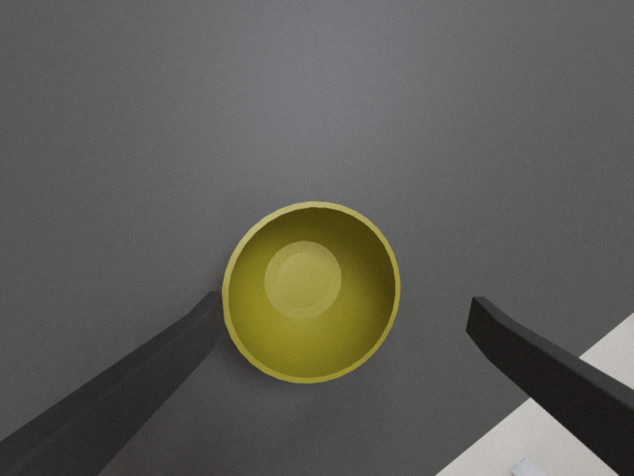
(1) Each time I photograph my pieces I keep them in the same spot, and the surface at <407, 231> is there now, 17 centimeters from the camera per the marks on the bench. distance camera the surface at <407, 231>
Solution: 17 centimeters.
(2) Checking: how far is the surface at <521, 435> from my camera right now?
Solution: 97.3 centimeters.
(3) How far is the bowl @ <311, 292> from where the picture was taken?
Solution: 15.5 centimeters.
